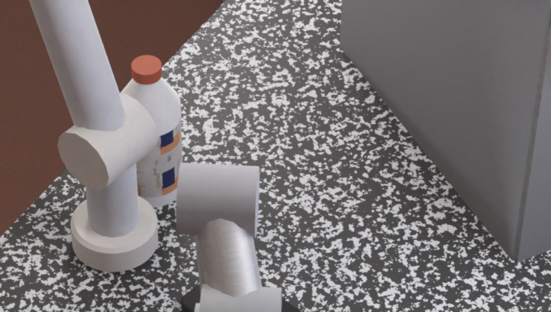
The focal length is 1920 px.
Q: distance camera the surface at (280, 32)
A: 2.2 meters
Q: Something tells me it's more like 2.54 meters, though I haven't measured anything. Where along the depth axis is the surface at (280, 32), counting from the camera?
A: 2.2 meters
